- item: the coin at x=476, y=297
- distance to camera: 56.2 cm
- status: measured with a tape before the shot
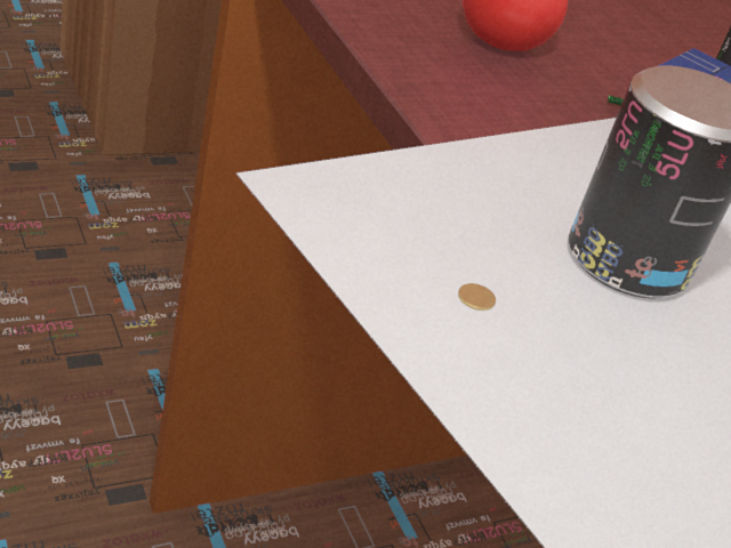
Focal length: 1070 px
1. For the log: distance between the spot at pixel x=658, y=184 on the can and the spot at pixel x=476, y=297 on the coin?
11 cm
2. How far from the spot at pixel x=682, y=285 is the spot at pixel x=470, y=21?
30.5 cm
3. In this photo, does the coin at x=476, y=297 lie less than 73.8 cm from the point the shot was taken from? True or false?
True
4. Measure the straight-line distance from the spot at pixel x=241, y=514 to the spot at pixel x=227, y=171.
53.5 cm
